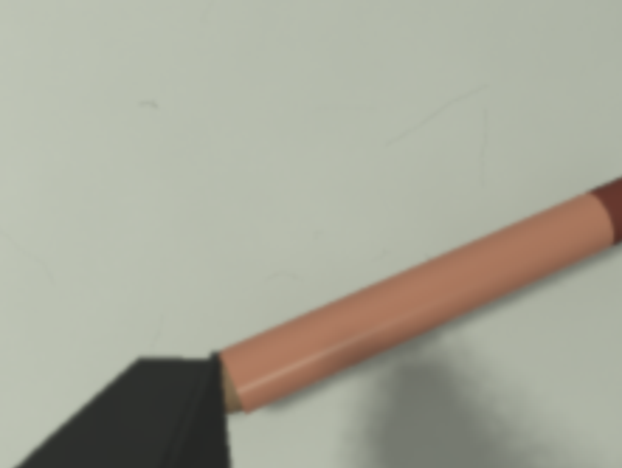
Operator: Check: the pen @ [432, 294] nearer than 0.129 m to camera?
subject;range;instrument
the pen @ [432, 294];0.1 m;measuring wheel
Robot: Yes.
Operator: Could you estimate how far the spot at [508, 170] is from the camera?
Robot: 0.11 m.
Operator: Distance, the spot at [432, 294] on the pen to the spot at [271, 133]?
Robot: 0.026 m.
